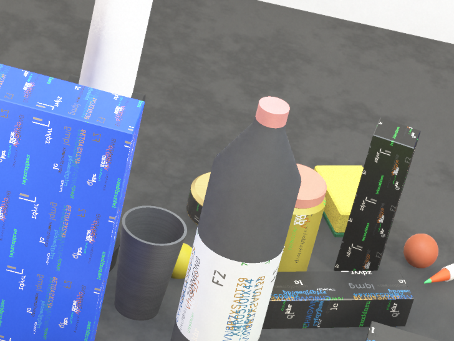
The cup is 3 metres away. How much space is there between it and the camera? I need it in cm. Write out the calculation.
Distance from the camera ≈ 300.0 cm (your figure)
There's nothing to calculate: the depth is 300.0 cm.
